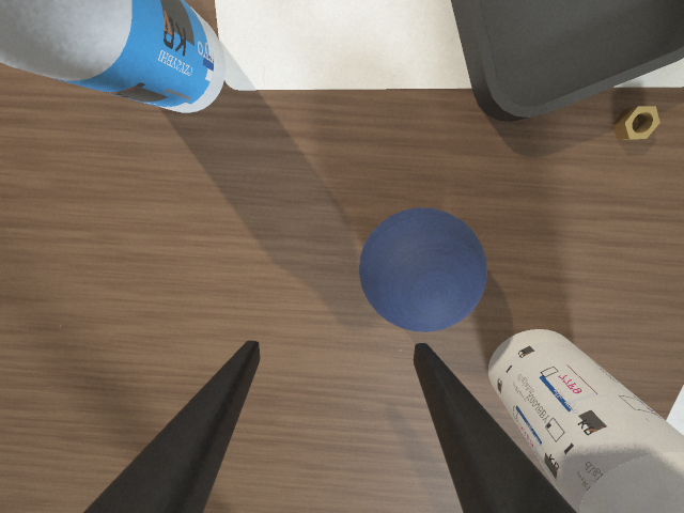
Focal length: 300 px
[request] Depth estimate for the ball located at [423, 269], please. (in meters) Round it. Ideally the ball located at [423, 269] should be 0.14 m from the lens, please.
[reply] about 0.13 m
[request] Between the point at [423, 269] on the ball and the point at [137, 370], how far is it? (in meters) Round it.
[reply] about 0.23 m
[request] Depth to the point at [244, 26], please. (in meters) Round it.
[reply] about 0.16 m
